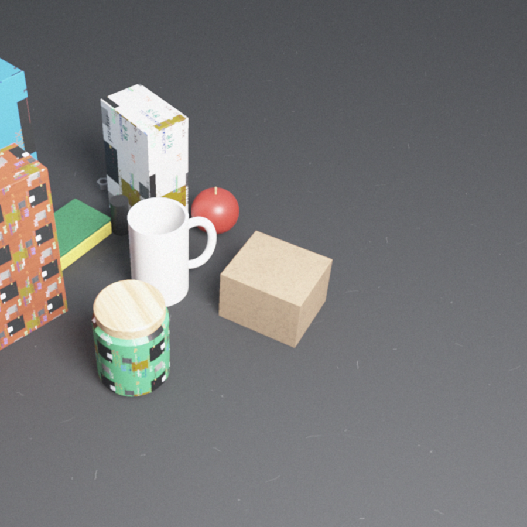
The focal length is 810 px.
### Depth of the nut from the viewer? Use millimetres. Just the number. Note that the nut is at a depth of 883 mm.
883

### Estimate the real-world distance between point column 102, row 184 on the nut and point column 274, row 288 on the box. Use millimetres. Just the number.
271

